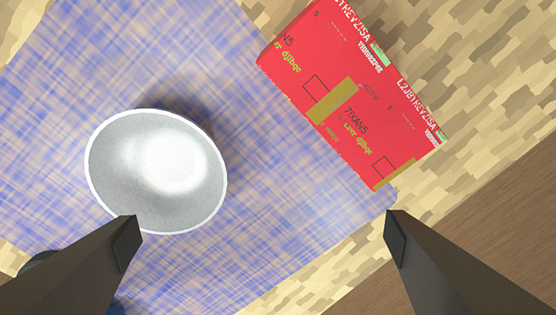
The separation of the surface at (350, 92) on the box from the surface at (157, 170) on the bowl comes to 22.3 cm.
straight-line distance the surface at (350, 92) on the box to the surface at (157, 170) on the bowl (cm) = 22.3
